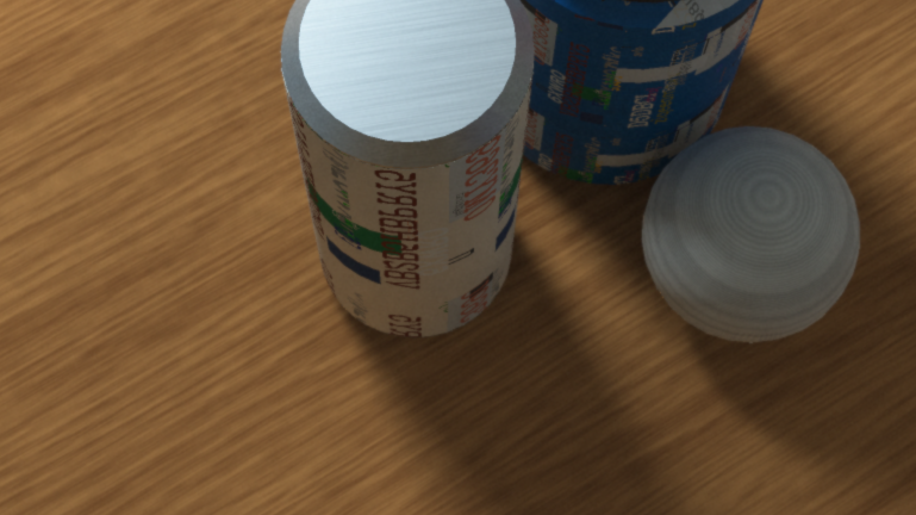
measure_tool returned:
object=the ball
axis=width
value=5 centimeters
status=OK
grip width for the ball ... 5 centimeters
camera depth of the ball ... 40 centimeters
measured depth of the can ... 33 centimeters
